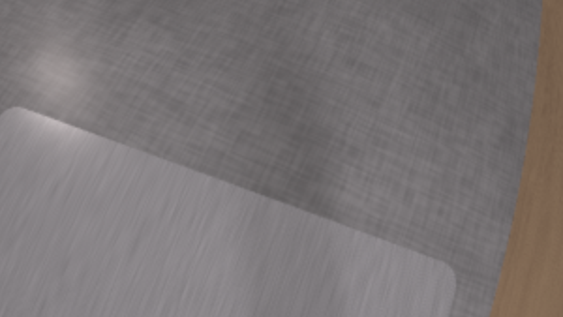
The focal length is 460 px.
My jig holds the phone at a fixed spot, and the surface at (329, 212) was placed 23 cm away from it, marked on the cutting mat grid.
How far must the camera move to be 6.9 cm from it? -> 16.1 cm
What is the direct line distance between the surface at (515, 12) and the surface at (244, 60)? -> 21.9 cm
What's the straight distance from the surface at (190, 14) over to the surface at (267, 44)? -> 5.3 cm
